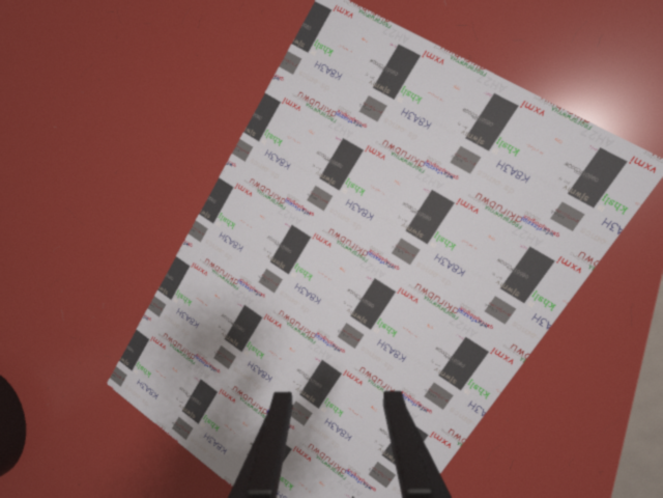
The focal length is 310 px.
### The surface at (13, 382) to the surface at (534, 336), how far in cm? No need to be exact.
36 centimeters

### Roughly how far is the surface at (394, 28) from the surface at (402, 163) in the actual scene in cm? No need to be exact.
8 centimeters

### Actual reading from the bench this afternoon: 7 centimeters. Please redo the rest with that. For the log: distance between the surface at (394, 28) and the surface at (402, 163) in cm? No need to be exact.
7 centimeters

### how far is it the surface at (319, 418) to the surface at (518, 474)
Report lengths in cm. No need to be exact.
10 centimeters

